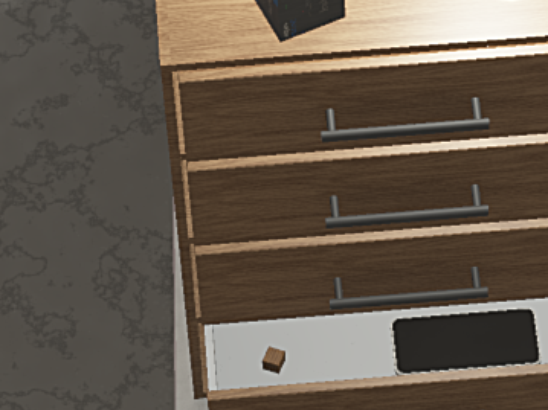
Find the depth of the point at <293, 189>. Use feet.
About 12.3 feet from the camera.
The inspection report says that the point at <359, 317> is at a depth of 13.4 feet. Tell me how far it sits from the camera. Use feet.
It's 13.4 feet, as stated.
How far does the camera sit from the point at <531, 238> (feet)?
It's 12.6 feet away.
